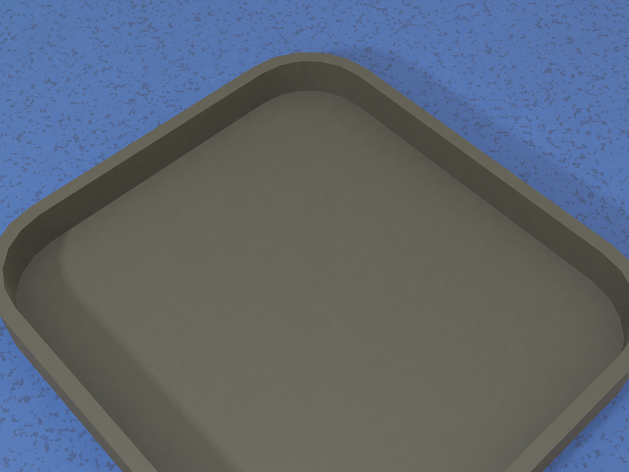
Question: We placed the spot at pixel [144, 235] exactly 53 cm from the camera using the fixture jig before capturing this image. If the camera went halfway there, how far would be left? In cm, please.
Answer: 26.5 cm

